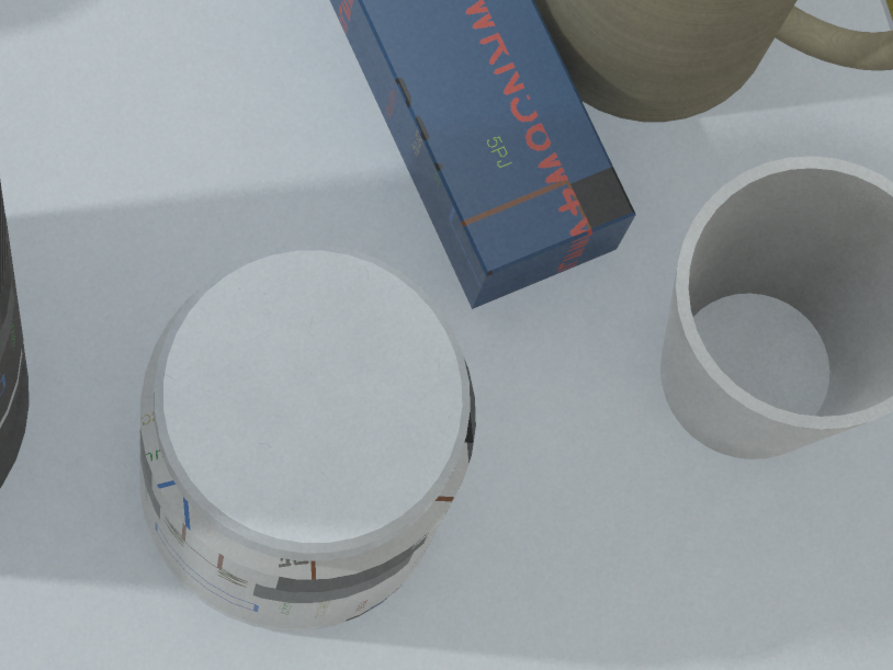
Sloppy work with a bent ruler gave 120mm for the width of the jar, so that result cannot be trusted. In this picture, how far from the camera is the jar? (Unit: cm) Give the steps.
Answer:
Real span ≈ 7.7 cm
Edges: (140, 437), (473, 437)
Span in pixels = 473 - 140 = 333 px
Focal length ≈ 3270 px
Depth = focal length × real span / span in pixels = 3270 × 7.7 / 333 = 75.6 cm
